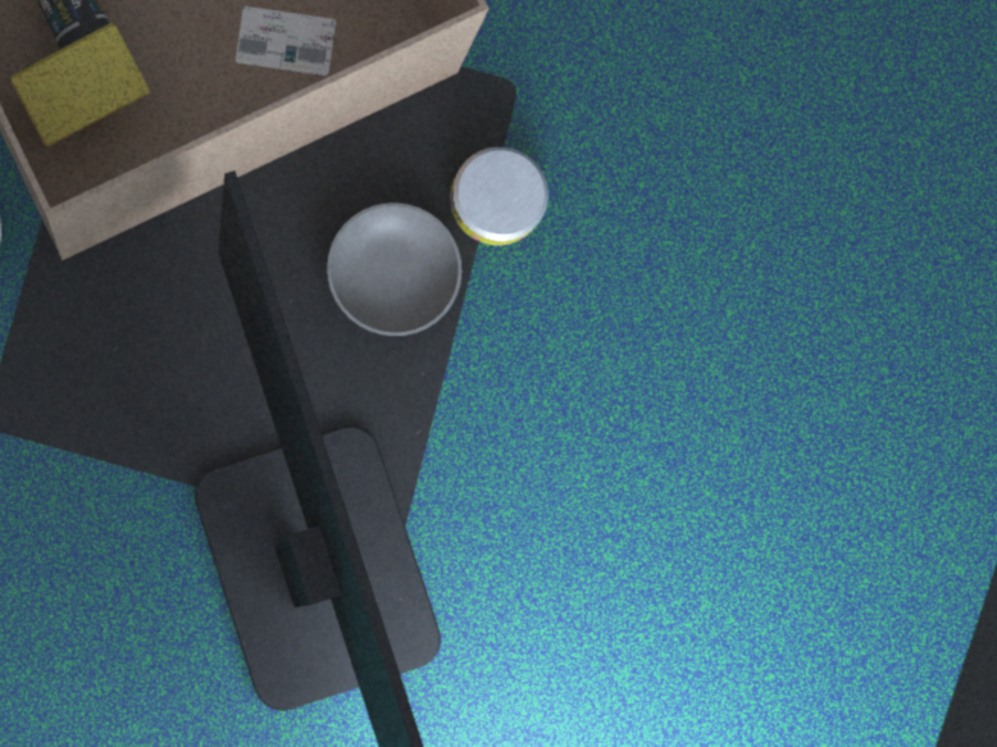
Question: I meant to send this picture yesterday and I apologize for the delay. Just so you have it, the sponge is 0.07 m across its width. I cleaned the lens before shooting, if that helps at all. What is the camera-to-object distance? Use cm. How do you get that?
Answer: Physical span = 7.0 cm (as stated)
Edges: (61, 49), (98, 120)
Span in the image = sqrt((98 - 61)**2 + (120 - 49)**2) = 80 px
Focal length ~ 2250 px
Distance = focal length * physical span / span in the image = 2250 * 7.0 / 80 = 196.9 cm
